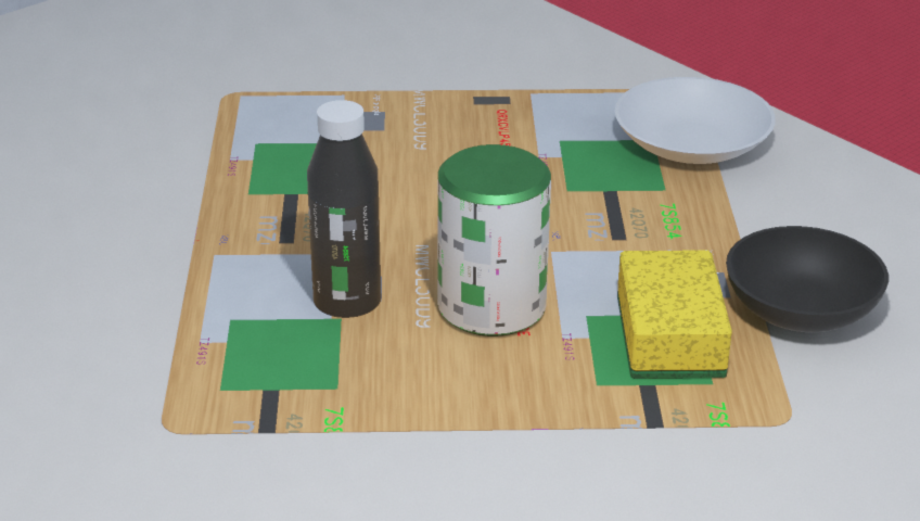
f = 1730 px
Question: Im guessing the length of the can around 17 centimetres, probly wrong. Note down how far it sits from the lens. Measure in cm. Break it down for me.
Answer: Actual size ≈ 12.7 cm
Edges: (494, 144), (494, 335)
Apparent size = 335 − 144 = 191 px
Depth = focal length × actual size / apparent size = 1730 × 12.7 / 191 = 115.0 cm
